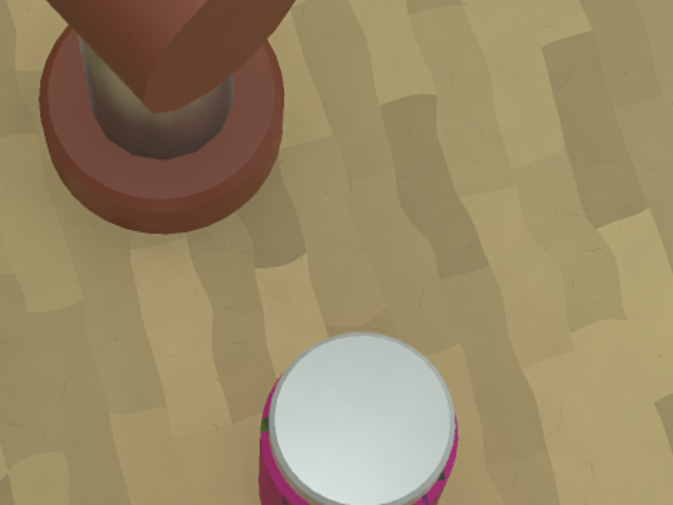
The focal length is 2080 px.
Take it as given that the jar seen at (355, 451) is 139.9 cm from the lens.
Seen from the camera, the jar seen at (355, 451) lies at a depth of 139.9 cm.
